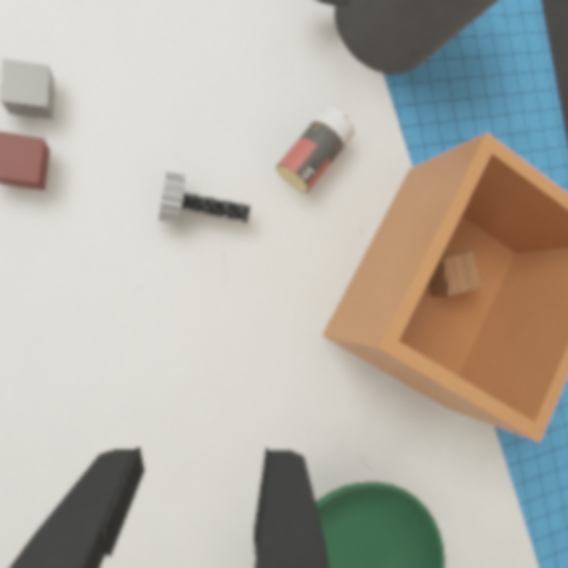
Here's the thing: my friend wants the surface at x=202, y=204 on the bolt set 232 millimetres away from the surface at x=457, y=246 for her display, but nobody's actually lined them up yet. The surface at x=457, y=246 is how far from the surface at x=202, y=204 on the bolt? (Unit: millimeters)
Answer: 180 millimetres
